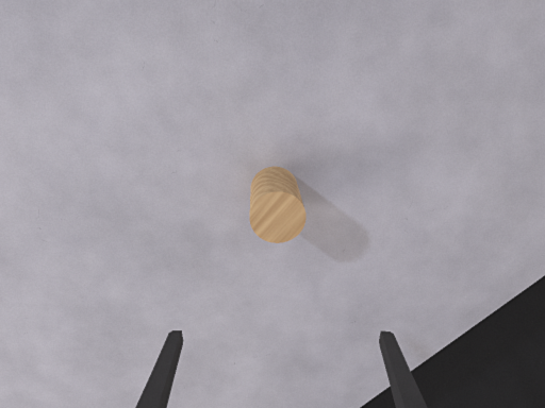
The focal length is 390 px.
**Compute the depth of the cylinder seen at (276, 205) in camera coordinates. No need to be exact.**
0.2 m.

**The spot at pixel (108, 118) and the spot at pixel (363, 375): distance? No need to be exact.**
0.27 m.

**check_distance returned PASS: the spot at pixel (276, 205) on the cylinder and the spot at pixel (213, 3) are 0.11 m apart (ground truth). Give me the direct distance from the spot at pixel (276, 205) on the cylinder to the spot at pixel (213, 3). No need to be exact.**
0.11 m.

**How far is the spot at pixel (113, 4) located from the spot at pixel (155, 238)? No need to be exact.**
0.14 m.

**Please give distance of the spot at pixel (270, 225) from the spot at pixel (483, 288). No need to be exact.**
0.18 m.

